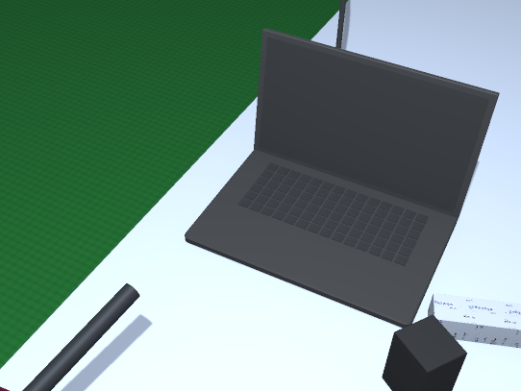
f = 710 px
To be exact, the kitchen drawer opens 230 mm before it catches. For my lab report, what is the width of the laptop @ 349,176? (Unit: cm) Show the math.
Depth ≈ 109.5 cm
Edges: (255, 135), (460, 214)
Size in the image = √((460 - 255)² + (214 - 135)²) = 220 px
Actual size = depth · size in the image / focal length = 109.5 · 220 / 710 = 33.9 cm
